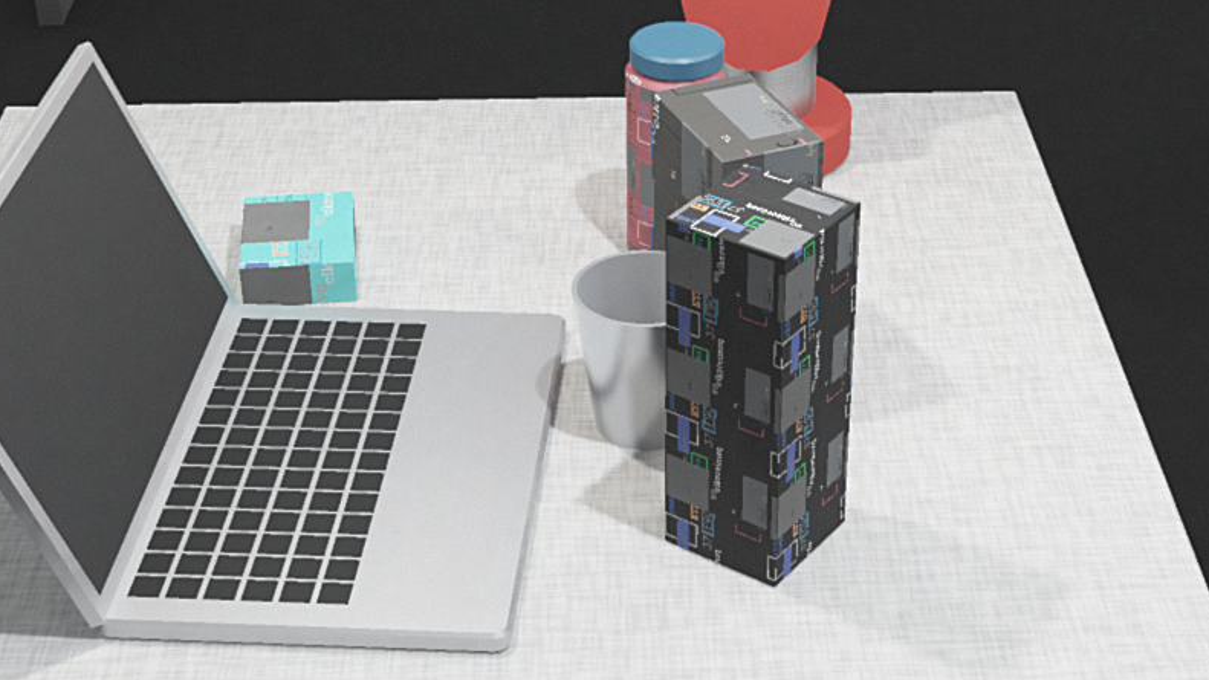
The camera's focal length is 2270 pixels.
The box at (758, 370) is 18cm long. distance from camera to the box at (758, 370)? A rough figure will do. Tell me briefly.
95cm from the camera.
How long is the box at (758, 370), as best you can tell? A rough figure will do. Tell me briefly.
No need to estimate: it's 18cm.
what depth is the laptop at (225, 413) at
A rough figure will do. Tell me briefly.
The depth is 110cm.
